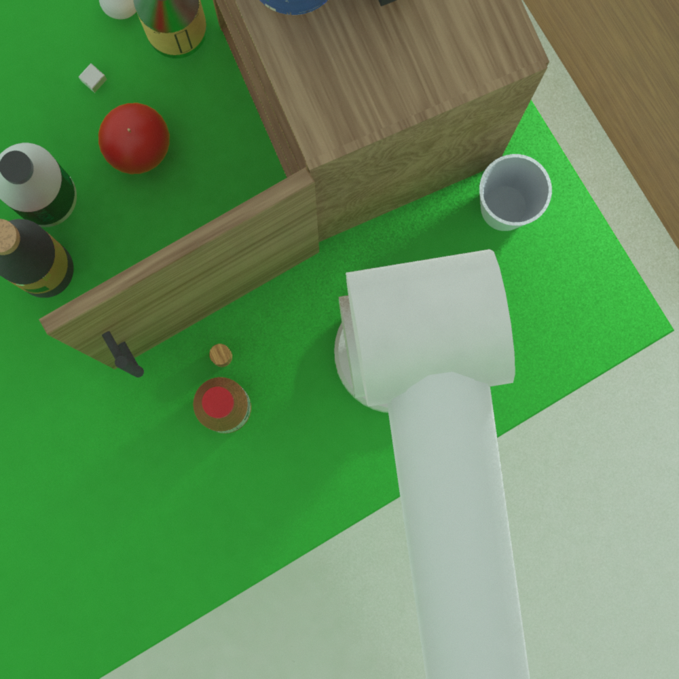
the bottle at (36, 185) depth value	158 cm.
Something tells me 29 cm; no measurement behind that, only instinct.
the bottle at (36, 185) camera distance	158 cm.
